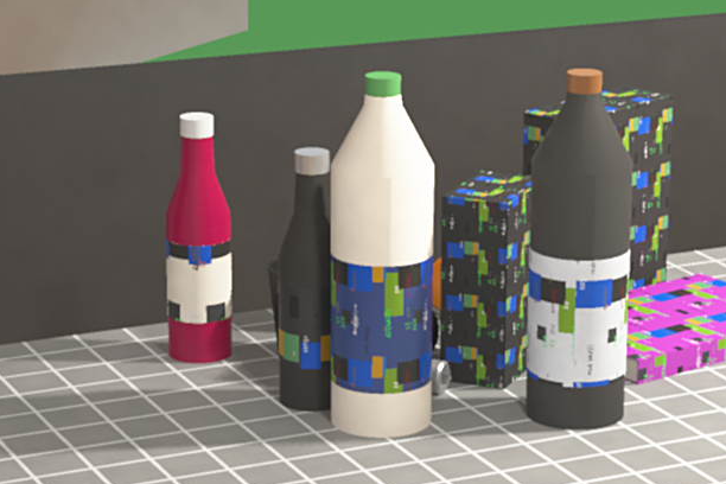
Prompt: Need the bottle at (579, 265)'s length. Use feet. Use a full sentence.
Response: The span of the bottle at (579, 265) along its longest direction is 1 foot.

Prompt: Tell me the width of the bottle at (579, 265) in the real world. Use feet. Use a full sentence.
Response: The physical width of the bottle at (579, 265) comes out to 0.3 feet.

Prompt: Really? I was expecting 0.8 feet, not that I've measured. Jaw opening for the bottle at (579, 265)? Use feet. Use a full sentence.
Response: In reality, the bottle at (579, 265) is 0.3 feet wide.

